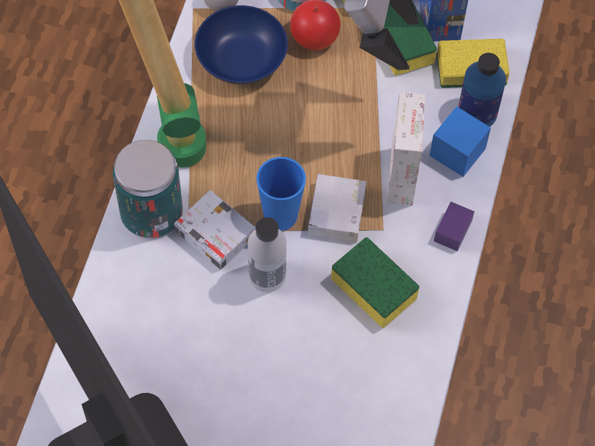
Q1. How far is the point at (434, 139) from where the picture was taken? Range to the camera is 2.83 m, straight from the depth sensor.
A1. I'll go with the given 2.83 m.

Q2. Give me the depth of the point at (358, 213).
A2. 2.79 m from the camera.

